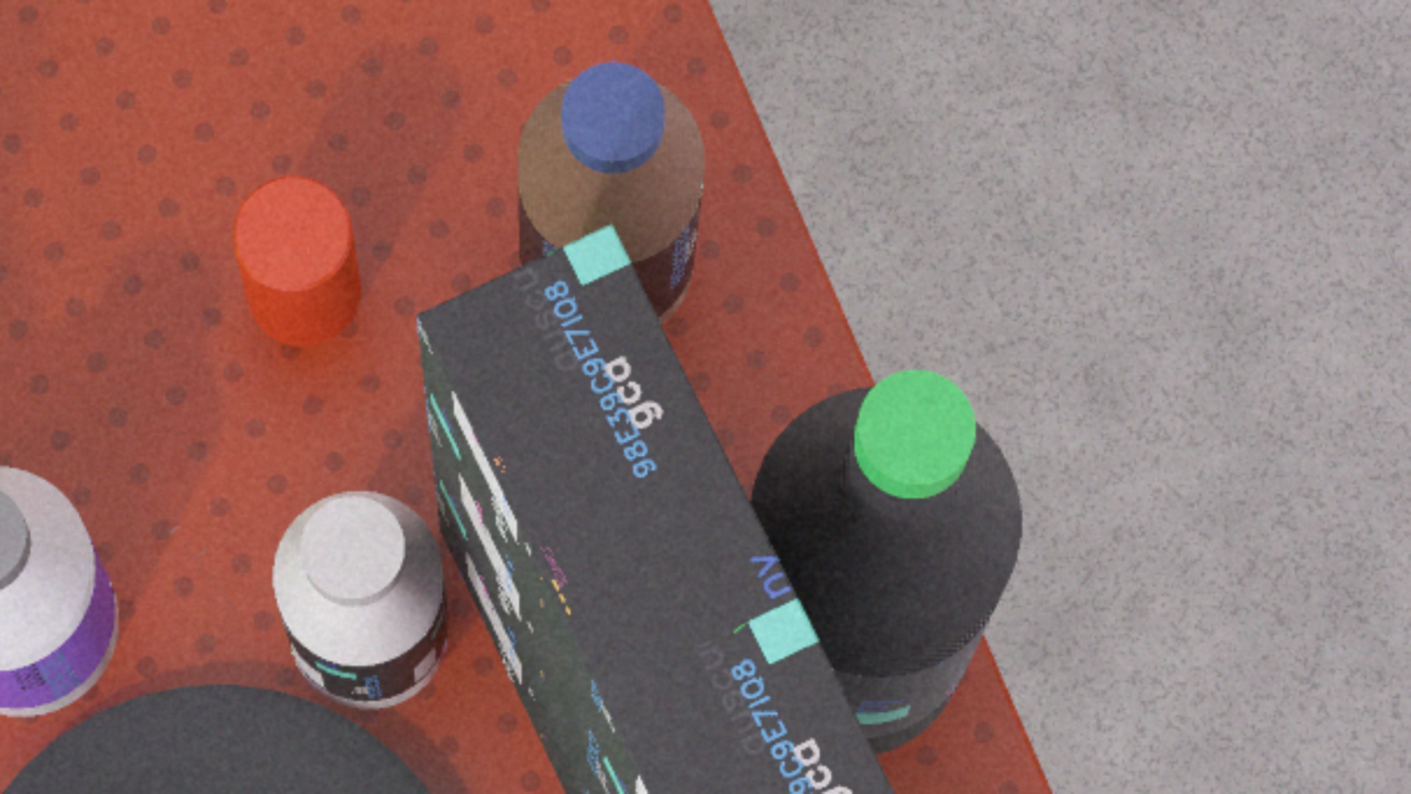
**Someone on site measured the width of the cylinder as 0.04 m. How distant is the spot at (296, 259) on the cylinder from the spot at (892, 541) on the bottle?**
About 0.3 m.

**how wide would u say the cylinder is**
0.04 m.

